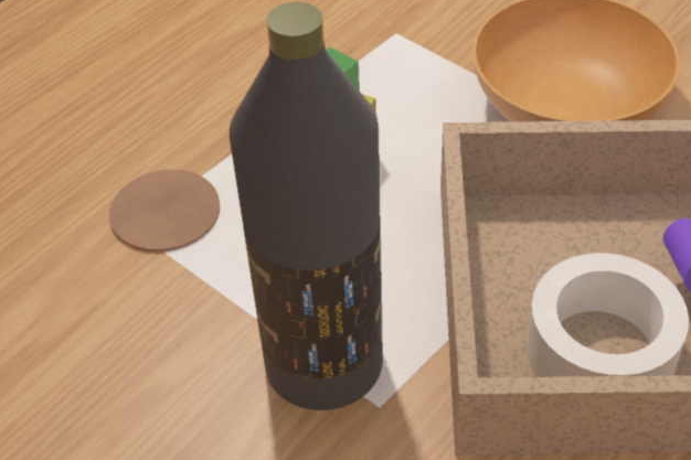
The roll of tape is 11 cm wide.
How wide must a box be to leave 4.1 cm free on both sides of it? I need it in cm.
19.2 cm.

